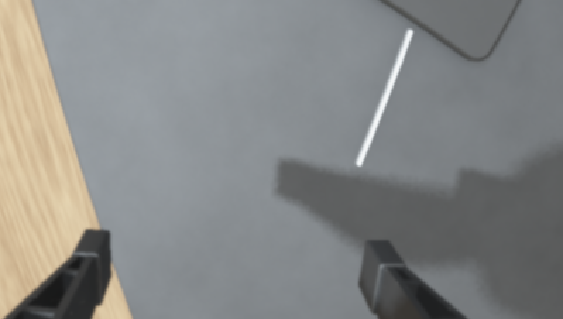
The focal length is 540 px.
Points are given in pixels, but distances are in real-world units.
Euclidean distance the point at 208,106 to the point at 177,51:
3 cm
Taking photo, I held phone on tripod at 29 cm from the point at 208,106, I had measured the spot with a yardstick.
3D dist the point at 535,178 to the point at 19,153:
94 cm
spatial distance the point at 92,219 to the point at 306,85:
84 cm
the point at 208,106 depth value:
29 cm
